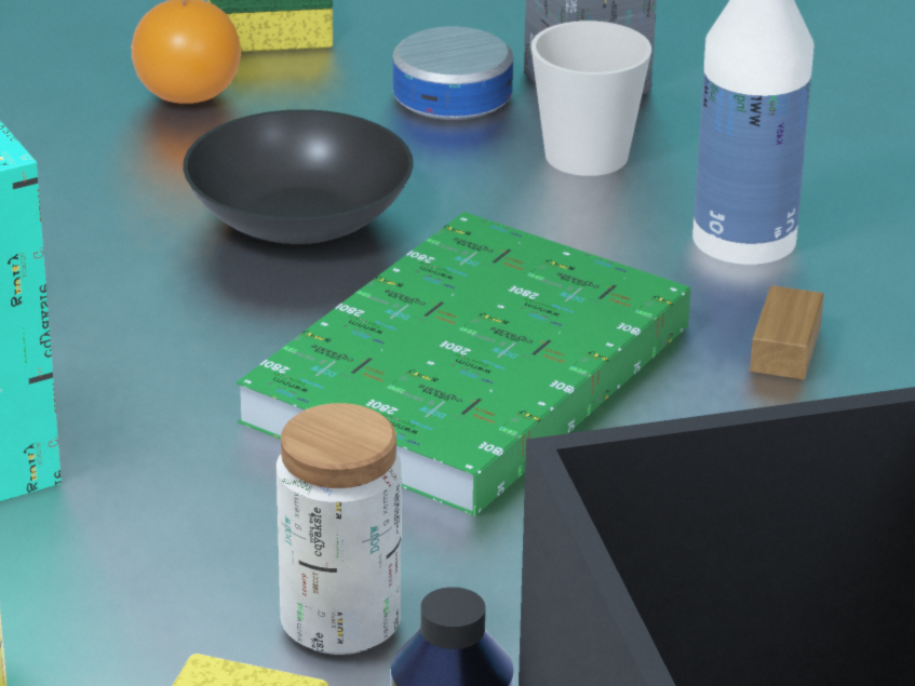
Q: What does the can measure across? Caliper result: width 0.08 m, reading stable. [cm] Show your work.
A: True size ≈ 8.0 cm (from the question)
No estimate is needed, so the answer is 8.0 cm.
